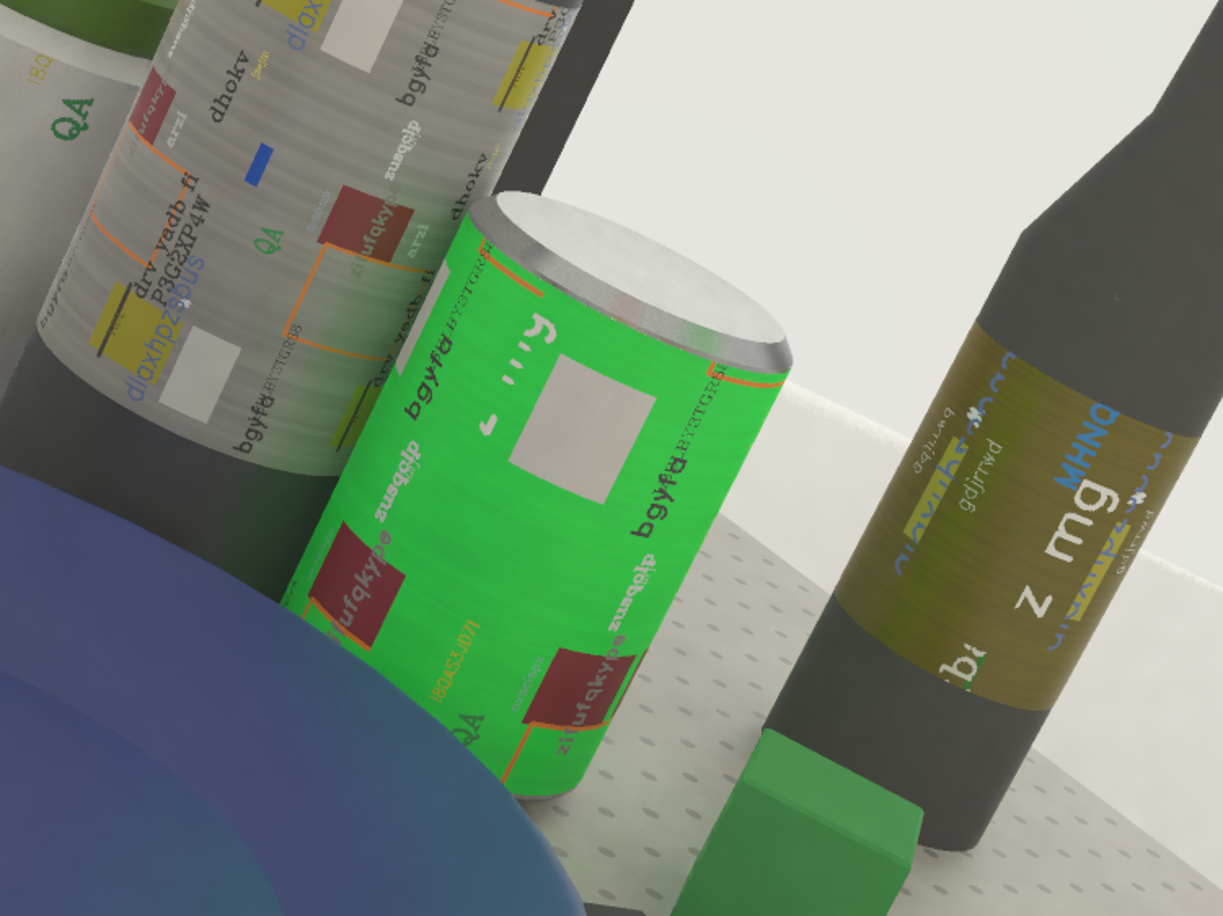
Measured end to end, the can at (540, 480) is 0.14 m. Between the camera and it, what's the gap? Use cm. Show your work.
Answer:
Actual size = 14.0 cm (from the question)
Edge pixels: (418, 702), (653, 242)
Size in the image = √((653 − 418)² + (702 − 242)²) = 517 px
Focal length ≈ 3060 px
Depth = focal length × actual size / size in the image = 3060 × 14.0 / 517 = 82.9 cm
